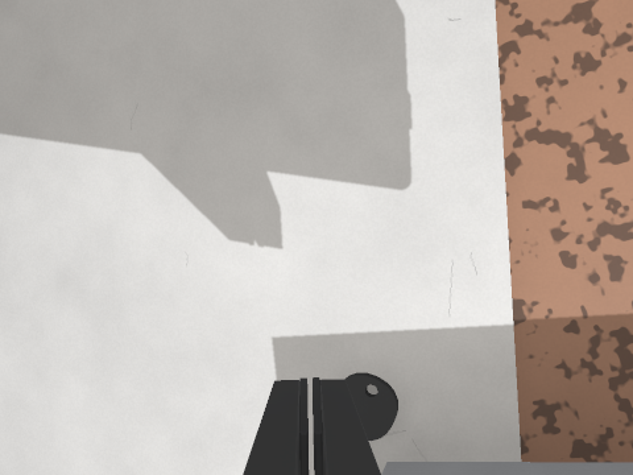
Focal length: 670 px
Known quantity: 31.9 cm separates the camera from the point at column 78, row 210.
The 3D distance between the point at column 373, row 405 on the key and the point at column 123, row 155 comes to 16 cm.
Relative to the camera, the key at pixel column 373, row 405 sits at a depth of 28.1 cm.
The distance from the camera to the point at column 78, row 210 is 31.9 cm.
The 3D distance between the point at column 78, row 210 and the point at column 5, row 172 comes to 4.5 cm.
